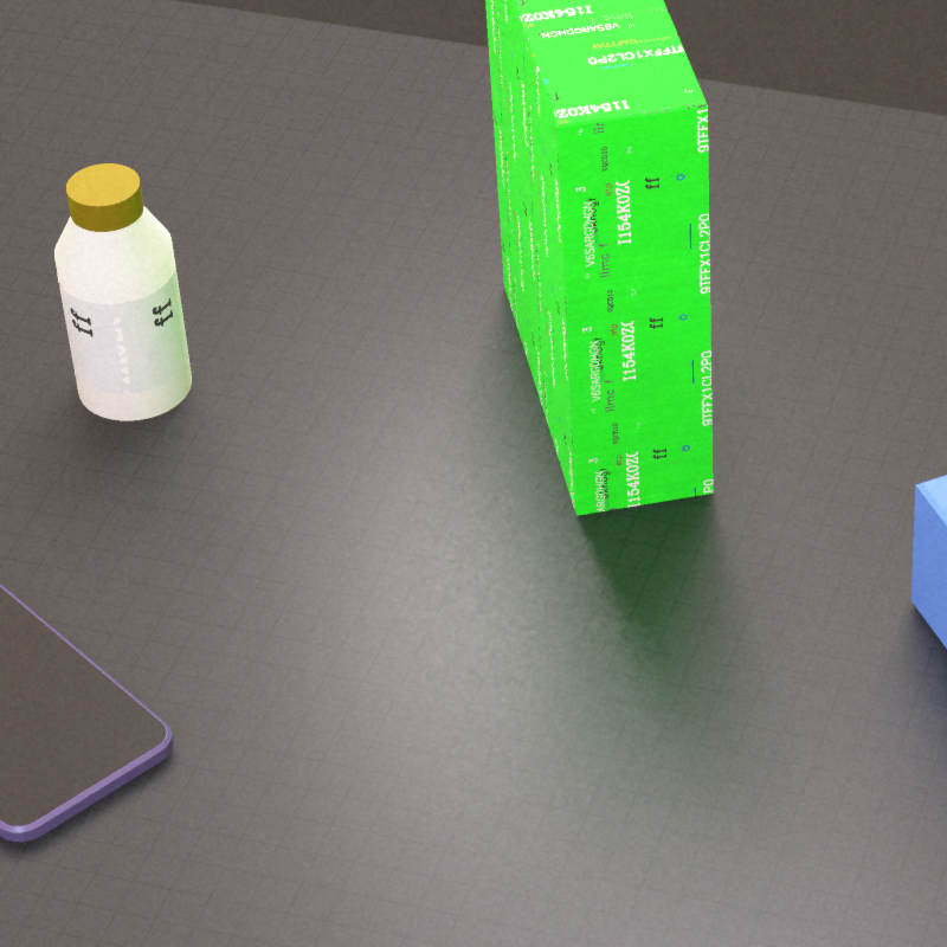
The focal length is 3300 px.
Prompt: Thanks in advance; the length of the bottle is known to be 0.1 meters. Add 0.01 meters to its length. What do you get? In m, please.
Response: 0.11 meters

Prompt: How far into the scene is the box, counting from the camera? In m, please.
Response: approx. 1.12 meters

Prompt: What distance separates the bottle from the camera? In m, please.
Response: approx. 1.21 meters

